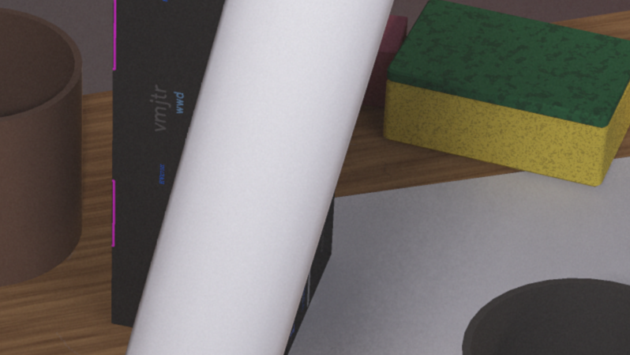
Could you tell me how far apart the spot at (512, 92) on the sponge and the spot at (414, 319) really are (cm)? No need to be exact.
Approximately 12 centimeters.
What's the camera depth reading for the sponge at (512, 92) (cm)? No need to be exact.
Approximately 137 centimeters.
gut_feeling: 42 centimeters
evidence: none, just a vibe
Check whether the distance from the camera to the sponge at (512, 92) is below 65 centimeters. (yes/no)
No.
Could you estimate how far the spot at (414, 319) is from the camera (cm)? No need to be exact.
Approximately 130 centimeters.
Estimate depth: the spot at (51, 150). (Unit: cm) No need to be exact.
Approximately 128 centimeters.
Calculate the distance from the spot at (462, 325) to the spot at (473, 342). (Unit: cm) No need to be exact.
Approximately 17 centimeters.
